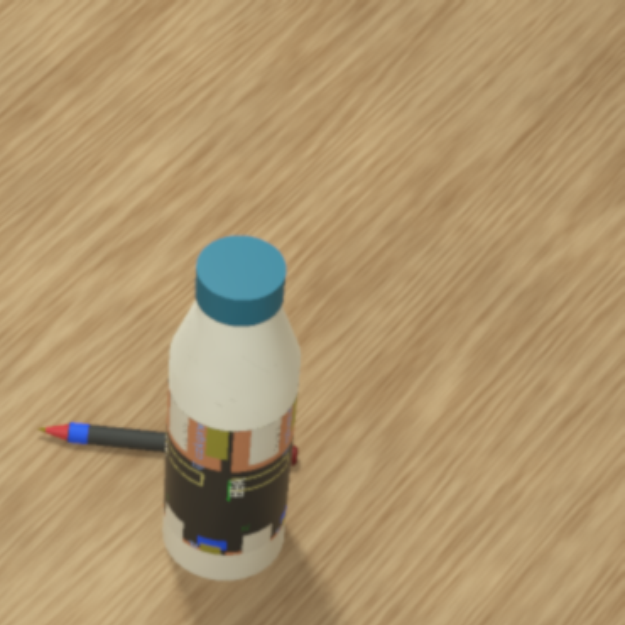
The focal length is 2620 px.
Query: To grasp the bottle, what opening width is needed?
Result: 0.044 m
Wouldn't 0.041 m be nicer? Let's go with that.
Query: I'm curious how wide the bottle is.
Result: 0.044 m
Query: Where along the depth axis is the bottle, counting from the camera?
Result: 0.891 m
